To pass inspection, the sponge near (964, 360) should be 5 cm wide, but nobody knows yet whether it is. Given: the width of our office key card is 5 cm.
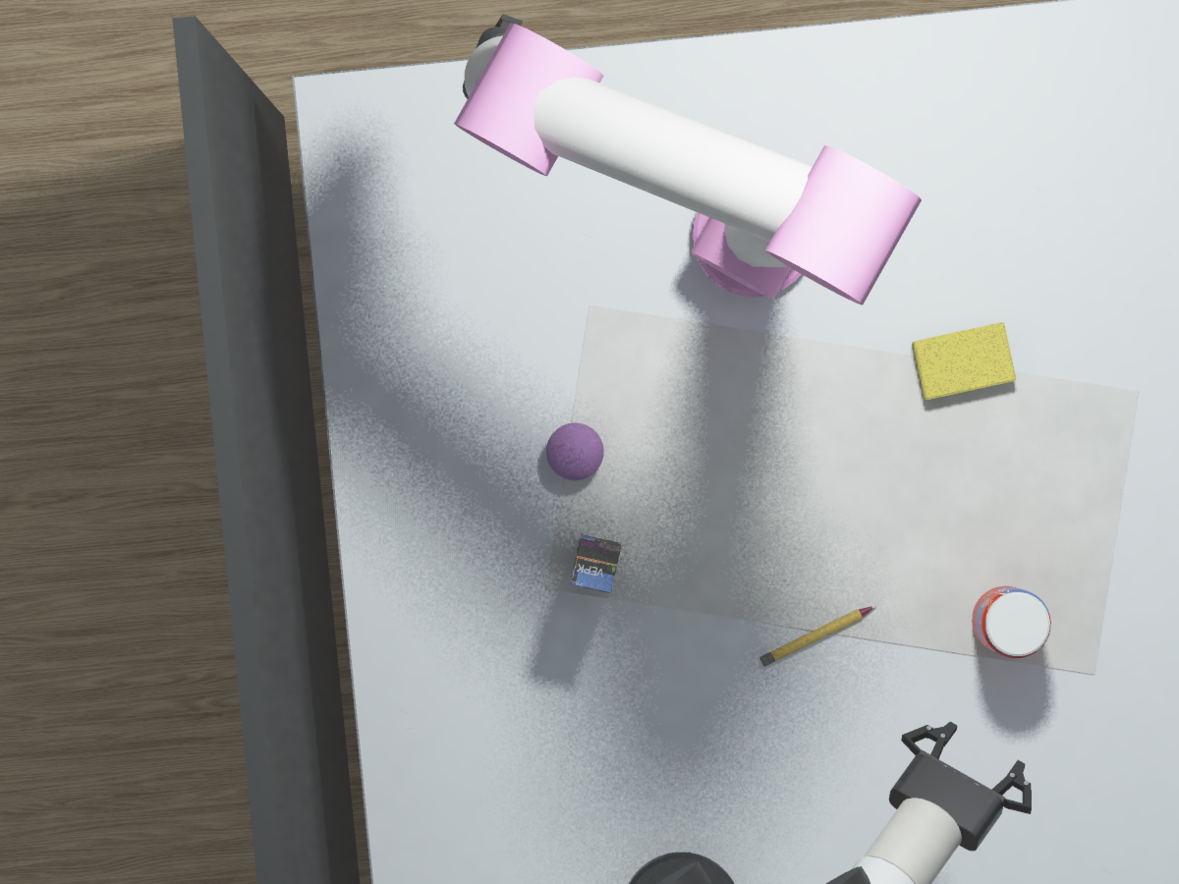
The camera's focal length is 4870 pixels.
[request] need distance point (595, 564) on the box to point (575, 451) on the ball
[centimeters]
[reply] 17 cm
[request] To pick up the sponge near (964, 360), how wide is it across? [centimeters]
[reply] 6 cm
